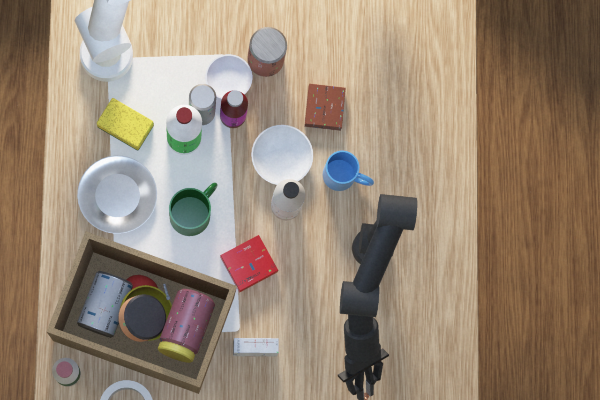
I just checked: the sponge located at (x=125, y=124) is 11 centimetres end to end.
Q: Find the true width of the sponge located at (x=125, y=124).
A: 7 centimetres
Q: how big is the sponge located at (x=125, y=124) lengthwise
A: 11 centimetres
